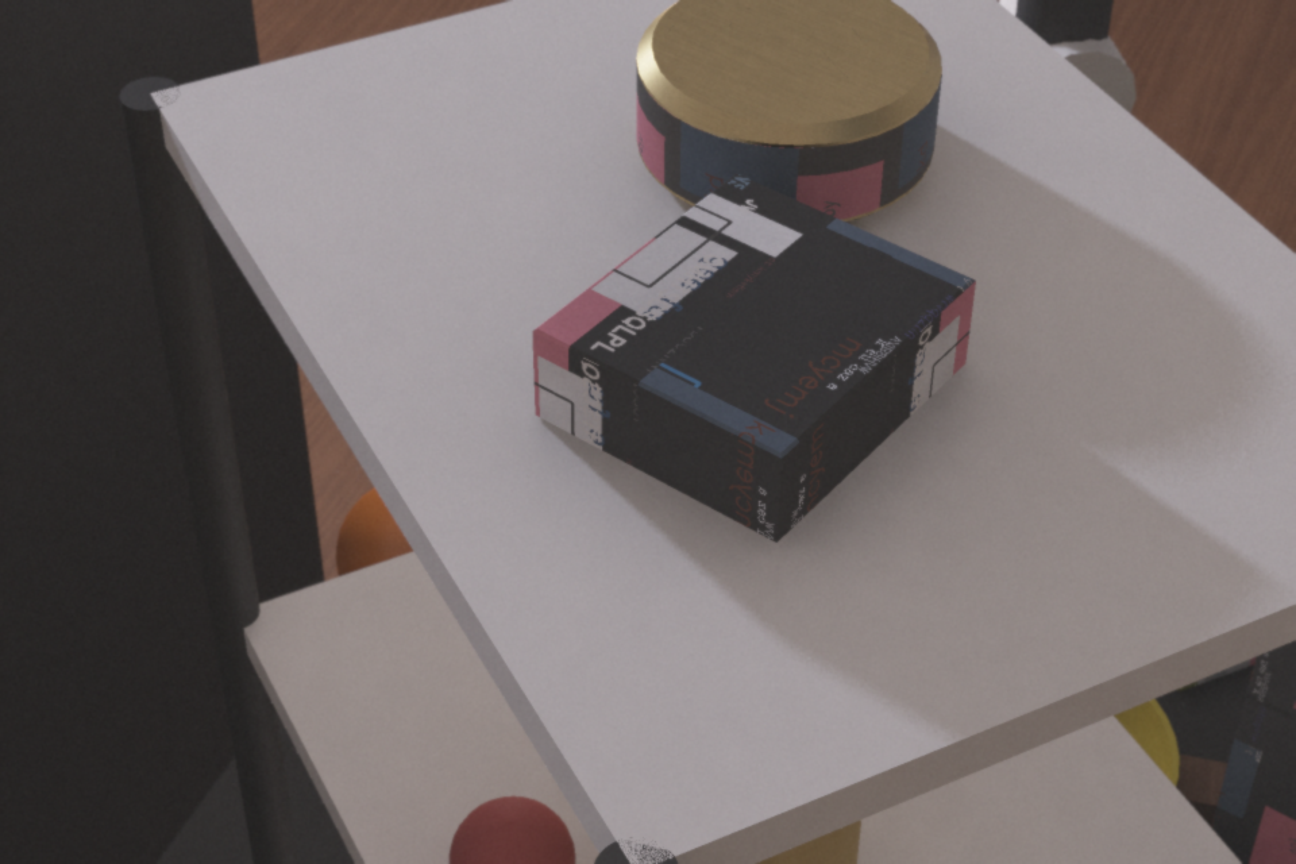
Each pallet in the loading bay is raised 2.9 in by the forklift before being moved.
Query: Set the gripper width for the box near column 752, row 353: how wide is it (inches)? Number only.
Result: 3.2
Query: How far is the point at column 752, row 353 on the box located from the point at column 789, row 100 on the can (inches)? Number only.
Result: 3.9
